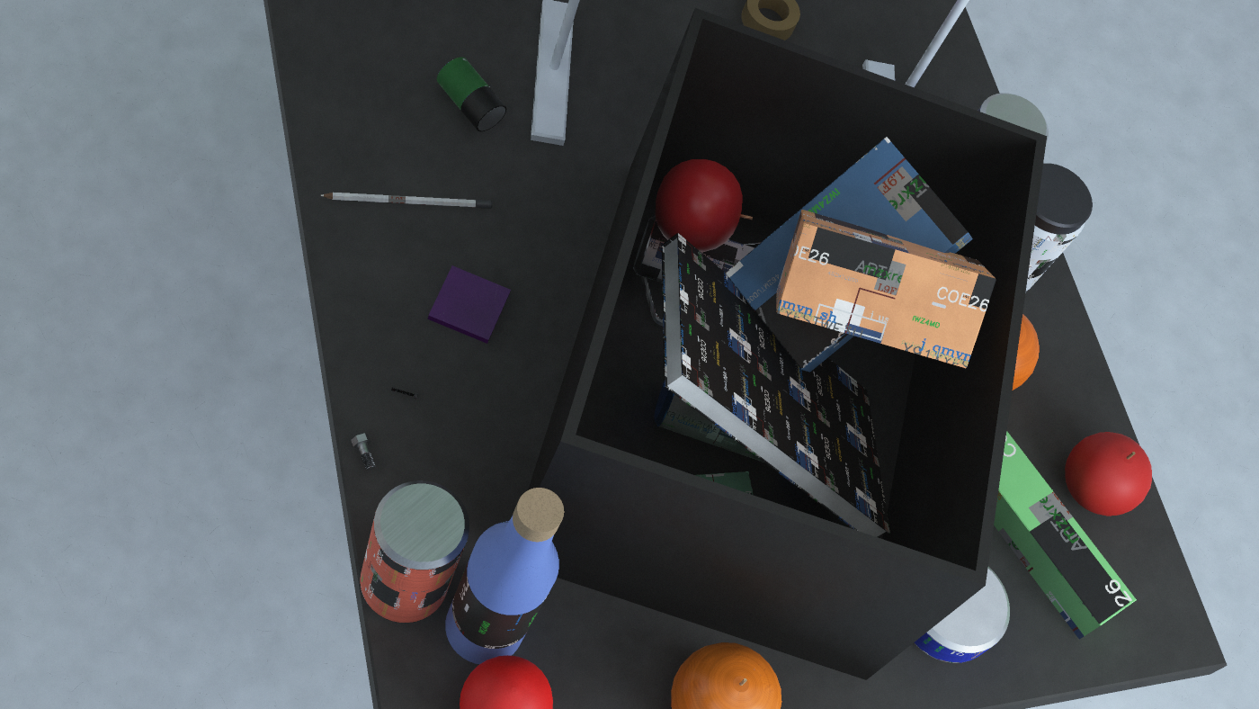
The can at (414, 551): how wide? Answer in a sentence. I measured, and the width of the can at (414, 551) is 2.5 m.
I think there's been a mix-up: it looks like 2.5 inches, not 2.5 m.

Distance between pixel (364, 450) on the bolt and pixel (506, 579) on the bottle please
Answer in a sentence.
It comes to 9.1 inches.

